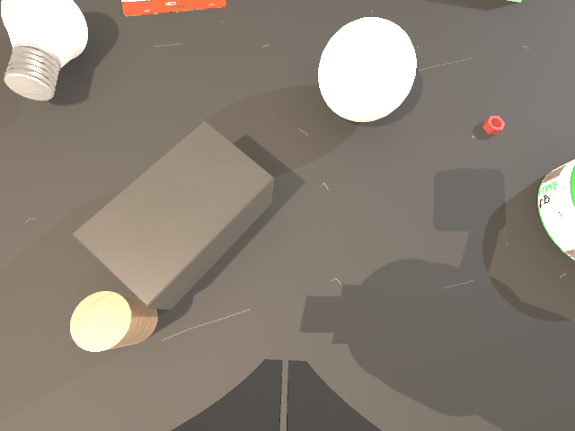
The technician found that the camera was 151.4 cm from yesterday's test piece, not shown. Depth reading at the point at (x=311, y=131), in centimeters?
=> 24.1 cm
